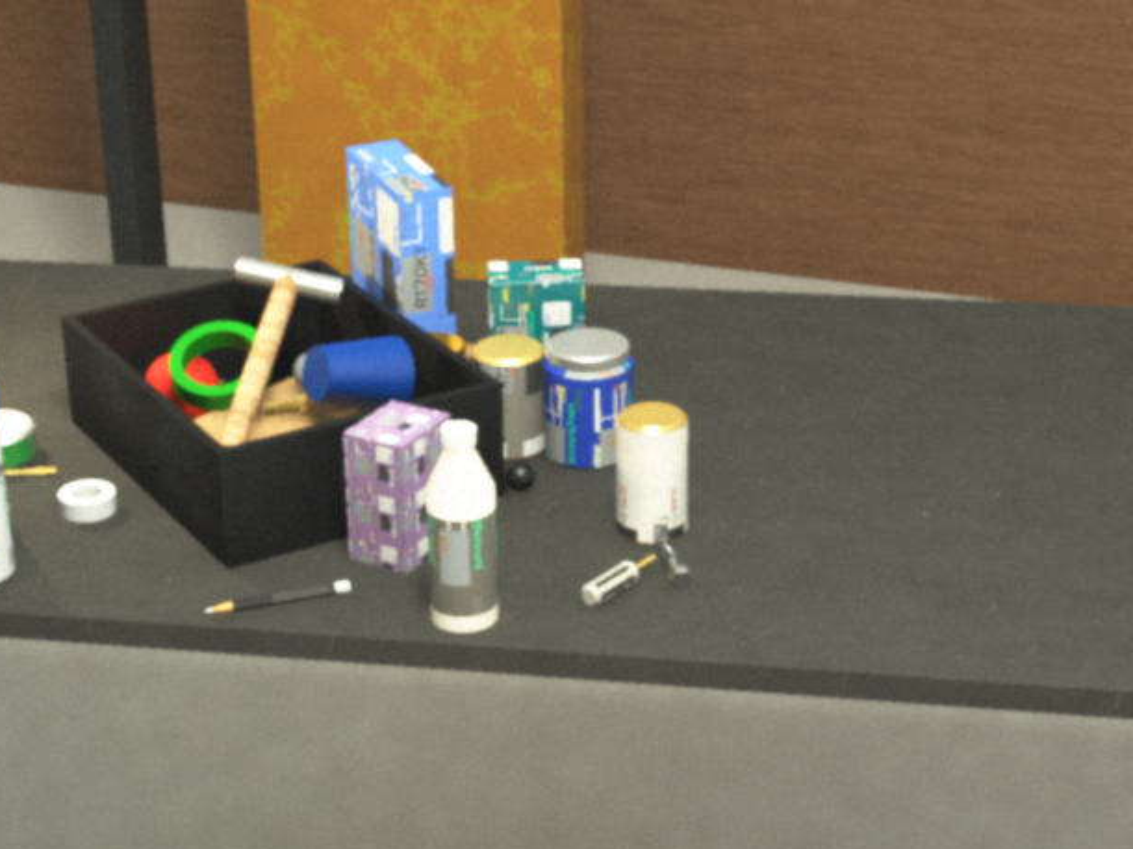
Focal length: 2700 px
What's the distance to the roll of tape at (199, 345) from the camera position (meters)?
about 2.77 metres
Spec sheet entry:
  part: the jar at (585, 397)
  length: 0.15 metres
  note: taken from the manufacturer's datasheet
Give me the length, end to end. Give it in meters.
0.15 metres
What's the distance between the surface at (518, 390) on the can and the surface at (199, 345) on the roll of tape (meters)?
about 0.36 metres
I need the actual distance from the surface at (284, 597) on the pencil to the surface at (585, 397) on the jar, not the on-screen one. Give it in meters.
about 0.42 metres
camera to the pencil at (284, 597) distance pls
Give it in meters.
about 2.64 metres
